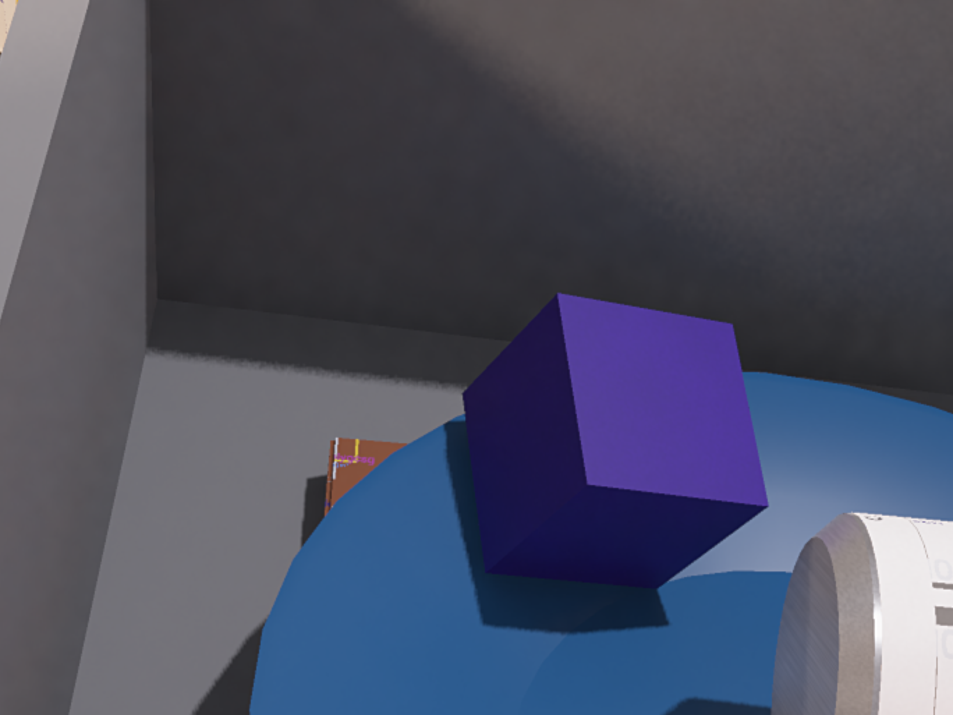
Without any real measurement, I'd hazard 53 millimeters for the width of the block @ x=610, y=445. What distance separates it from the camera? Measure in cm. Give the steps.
Actual span: about 5.0 cm
Opposite edges: (471, 458), (750, 422)
Apparent span = sqrt((750 - 471)^2 + (458 - 422)^2) = 281 px
Focal length: about 1880 px
Depth = focal length * actual span / apparent span = 1880 * 5.0 / 281 = 33.5 cm
